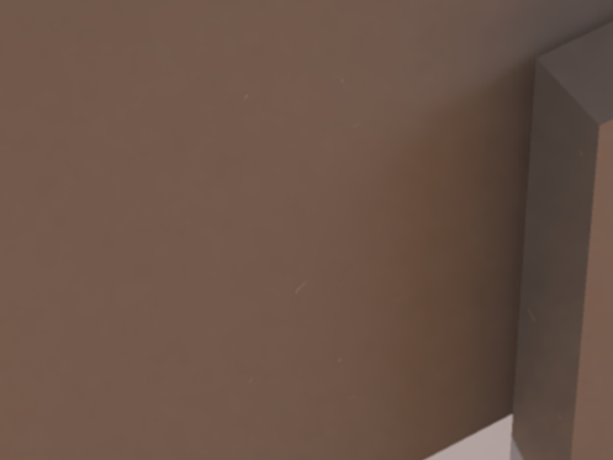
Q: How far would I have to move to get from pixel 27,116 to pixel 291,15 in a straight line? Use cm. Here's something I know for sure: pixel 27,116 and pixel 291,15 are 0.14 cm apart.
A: It looks closer to 7 cm, so I'd double-check that 0.14 cm.
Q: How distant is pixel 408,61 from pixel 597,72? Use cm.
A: 5 cm
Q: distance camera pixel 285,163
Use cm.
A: 86 cm
